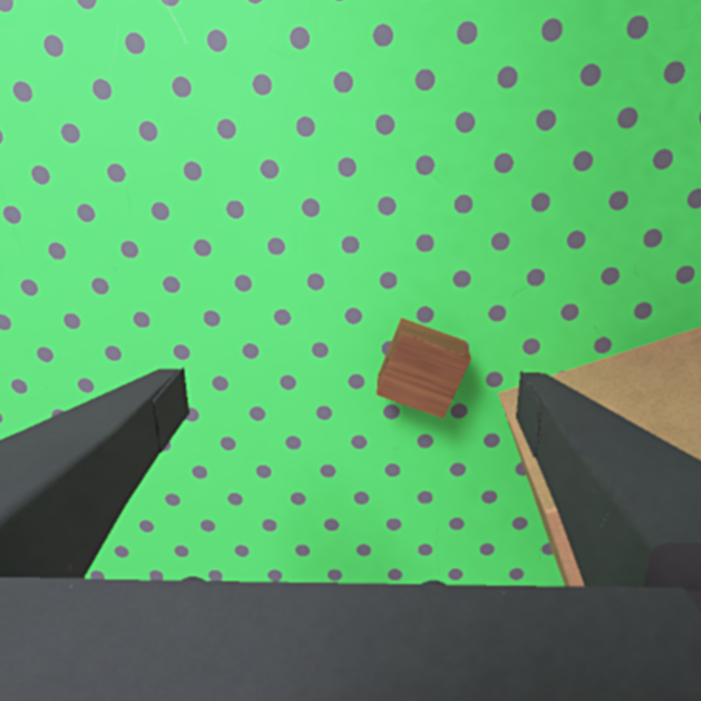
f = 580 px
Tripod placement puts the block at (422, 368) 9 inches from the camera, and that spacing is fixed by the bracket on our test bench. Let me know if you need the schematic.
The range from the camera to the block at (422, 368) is 9 inches.
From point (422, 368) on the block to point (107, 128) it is 6 inches.
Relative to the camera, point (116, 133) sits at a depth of 9 inches.
